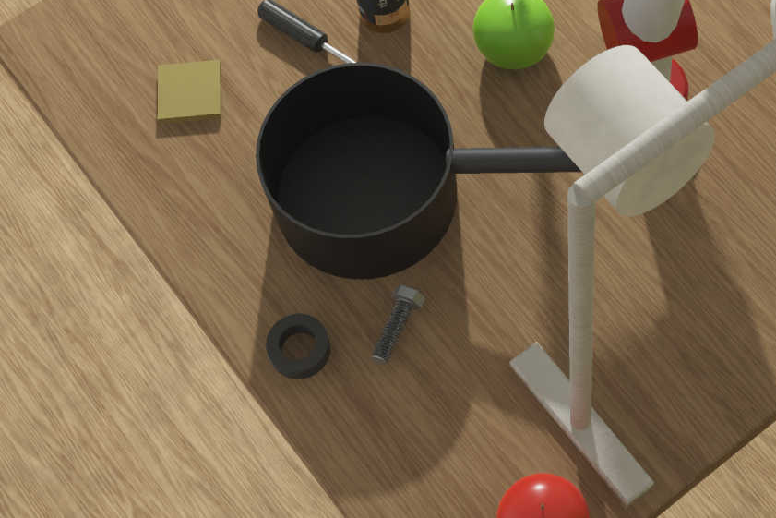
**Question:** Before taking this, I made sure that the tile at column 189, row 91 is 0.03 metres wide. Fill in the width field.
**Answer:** 0.03 metres.

